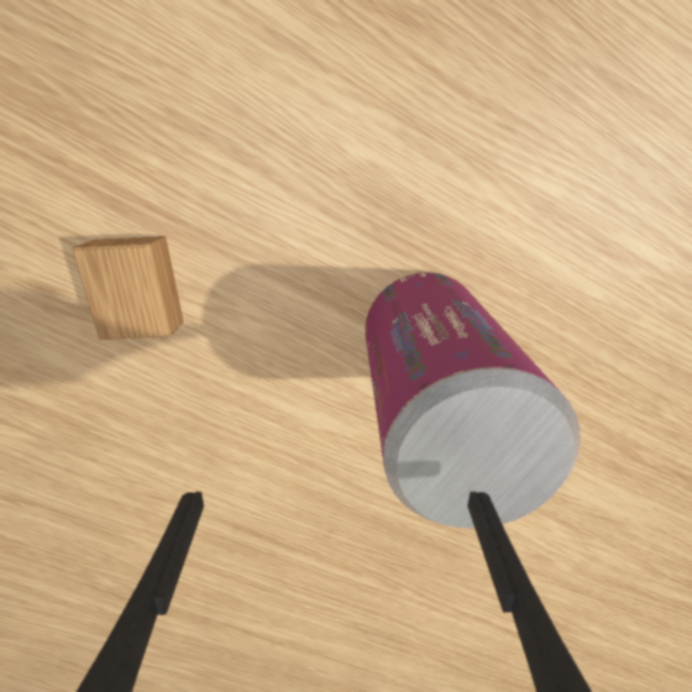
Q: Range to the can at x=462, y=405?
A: 13.4 cm.
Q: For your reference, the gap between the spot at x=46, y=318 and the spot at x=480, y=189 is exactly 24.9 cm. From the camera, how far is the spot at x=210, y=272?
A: 23.9 cm.
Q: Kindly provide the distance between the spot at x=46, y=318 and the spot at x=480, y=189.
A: 24.9 cm.
